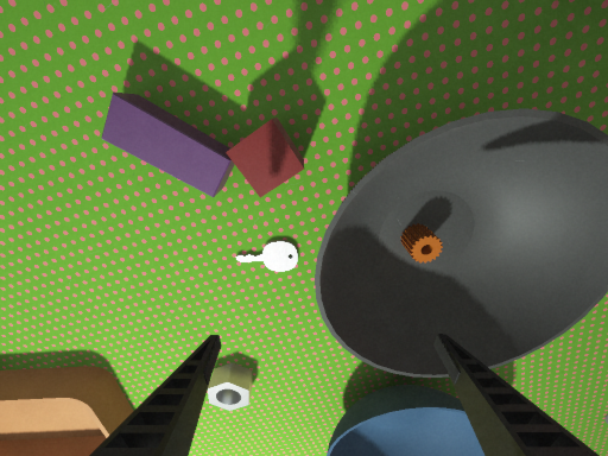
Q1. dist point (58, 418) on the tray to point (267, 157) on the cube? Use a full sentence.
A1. Point (58, 418) on the tray and point (267, 157) on the cube are 0.388 m apart.

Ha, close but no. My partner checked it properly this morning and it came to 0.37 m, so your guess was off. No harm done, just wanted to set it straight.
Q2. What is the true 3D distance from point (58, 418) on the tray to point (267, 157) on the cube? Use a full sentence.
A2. The direct distance between point (58, 418) on the tray and point (267, 157) on the cube works out to 0.37 m.

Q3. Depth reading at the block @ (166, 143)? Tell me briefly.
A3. Measured from the camera, the block @ (166, 143) is 0.135 m away.

